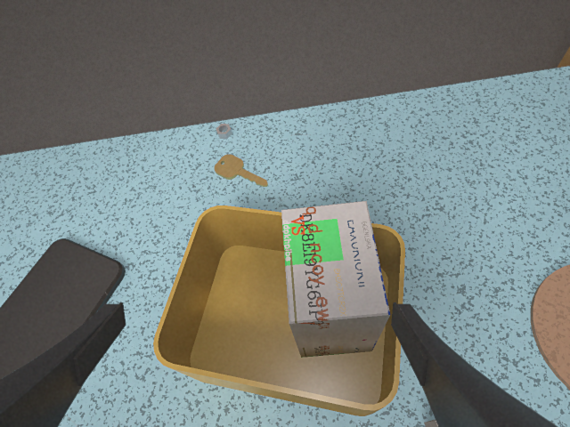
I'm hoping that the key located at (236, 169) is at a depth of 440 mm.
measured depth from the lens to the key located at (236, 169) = 330 mm.
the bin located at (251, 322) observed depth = 260 mm.
